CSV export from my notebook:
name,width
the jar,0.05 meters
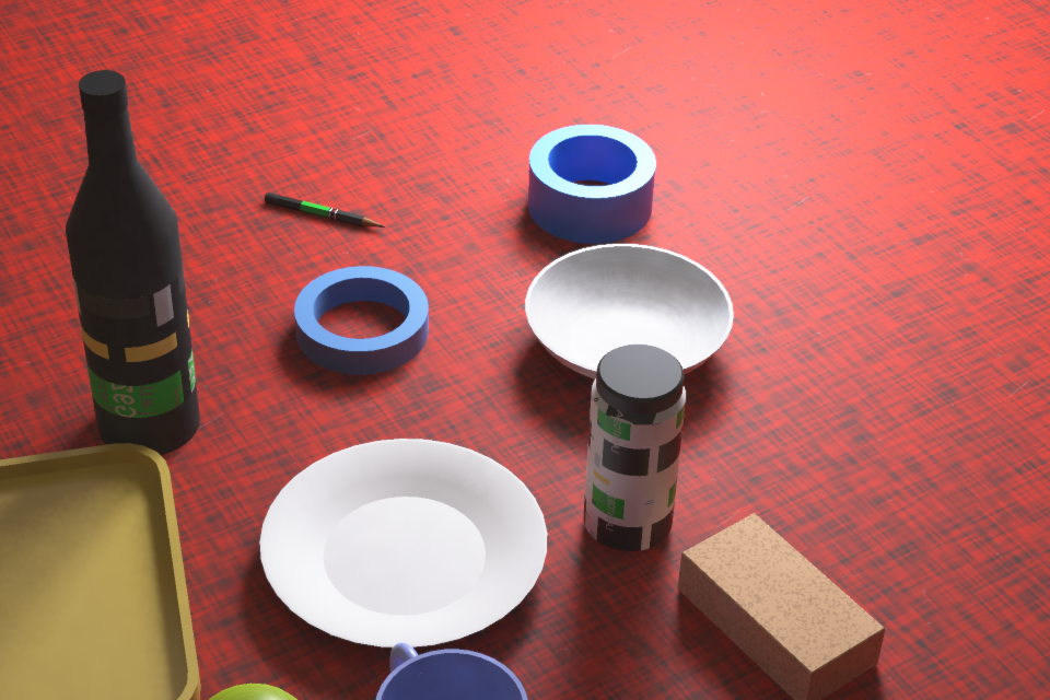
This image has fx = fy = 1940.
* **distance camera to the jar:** 1.05 meters
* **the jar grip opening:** 0.05 meters
